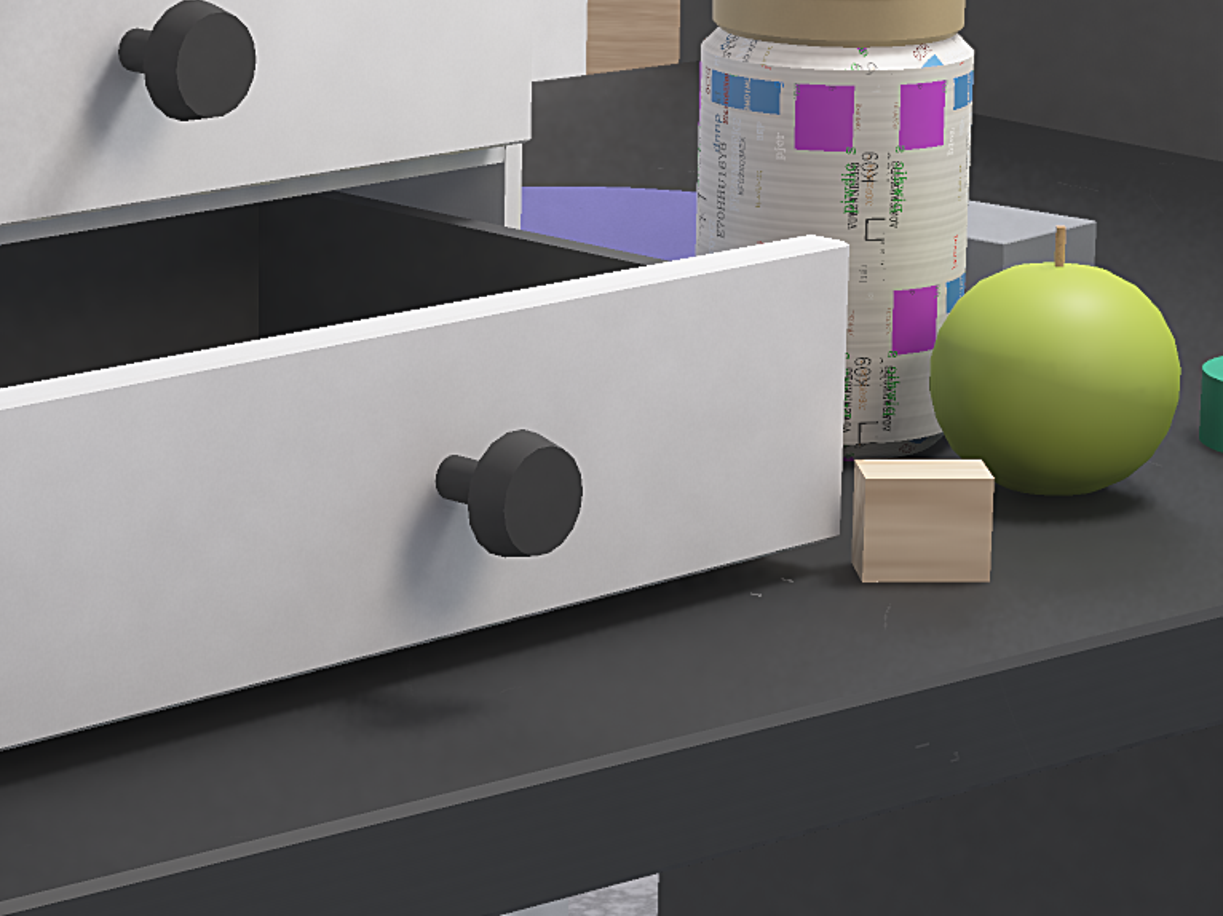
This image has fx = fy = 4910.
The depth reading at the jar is 124.1 cm.
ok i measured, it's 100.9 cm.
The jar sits 100.9 cm from the camera.
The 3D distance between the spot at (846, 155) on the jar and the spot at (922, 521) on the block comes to 10.4 cm.
